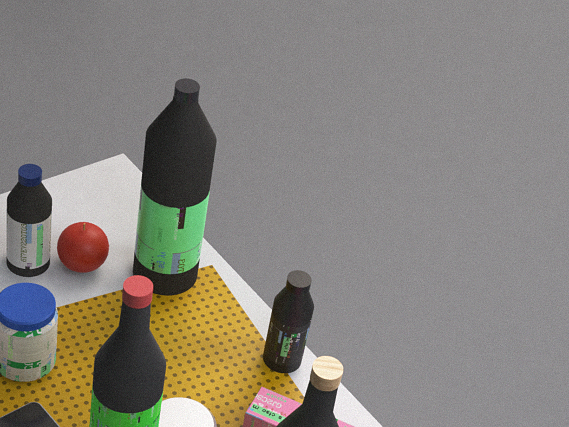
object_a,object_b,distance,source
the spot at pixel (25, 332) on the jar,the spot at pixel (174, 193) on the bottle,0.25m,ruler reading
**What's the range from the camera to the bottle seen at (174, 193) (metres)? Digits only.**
1.55

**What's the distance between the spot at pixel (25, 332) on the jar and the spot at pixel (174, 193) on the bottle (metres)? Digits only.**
0.25

